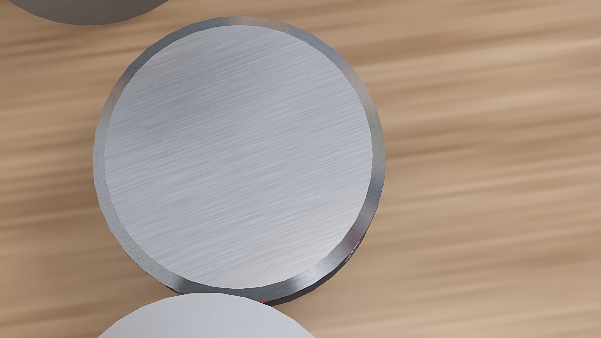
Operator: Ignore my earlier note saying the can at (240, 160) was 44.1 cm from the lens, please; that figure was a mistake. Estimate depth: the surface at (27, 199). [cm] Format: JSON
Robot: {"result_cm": 38.2}
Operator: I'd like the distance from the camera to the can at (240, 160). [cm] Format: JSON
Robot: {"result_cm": 34.9}
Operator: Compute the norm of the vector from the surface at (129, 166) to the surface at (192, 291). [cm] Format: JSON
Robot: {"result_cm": 4}
